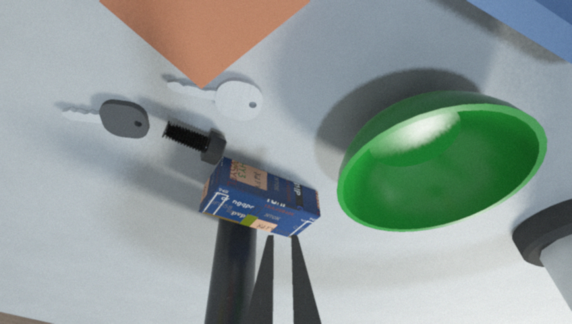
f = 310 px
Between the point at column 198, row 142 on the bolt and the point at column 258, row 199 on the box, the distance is 0.05 m.
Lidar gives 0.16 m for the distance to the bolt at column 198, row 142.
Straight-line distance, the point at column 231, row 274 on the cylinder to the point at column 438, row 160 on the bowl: 0.14 m.
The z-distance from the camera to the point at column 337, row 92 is 0.15 m.
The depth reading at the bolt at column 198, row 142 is 0.16 m.
